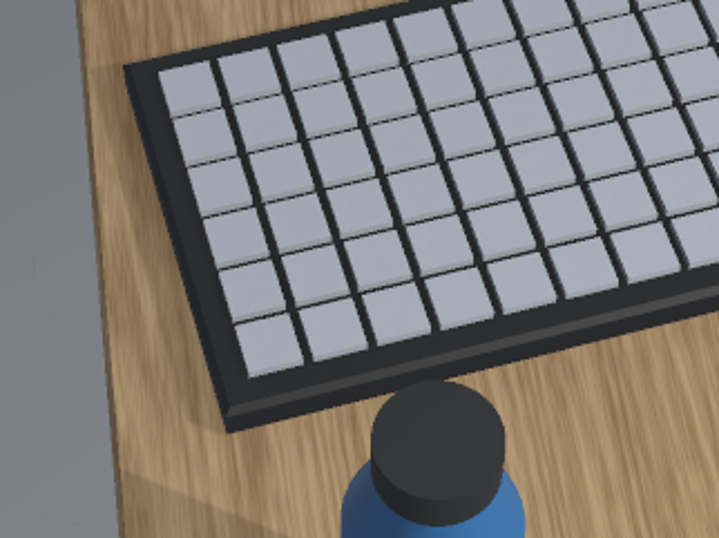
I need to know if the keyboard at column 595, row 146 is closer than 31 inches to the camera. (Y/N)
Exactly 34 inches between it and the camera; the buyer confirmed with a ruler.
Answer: N
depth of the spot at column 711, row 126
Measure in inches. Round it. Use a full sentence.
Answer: The depth of the spot at column 711, row 126 is 34 inches.
